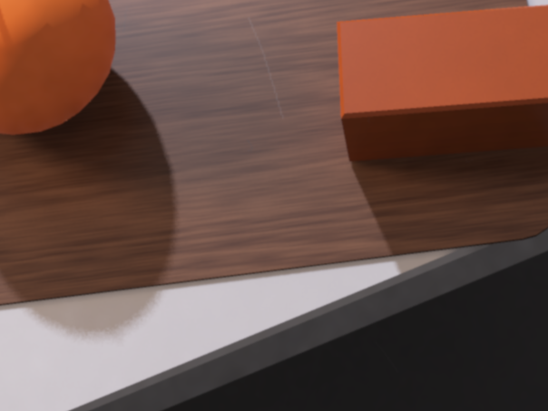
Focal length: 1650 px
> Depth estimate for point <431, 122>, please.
0.543 m
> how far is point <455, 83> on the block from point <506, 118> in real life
0.021 m
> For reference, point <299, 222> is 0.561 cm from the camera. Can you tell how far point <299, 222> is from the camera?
I think there's been a mix-up: it looks like 0.561 m, not 0.561 cm.
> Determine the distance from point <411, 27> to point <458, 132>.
0.038 m
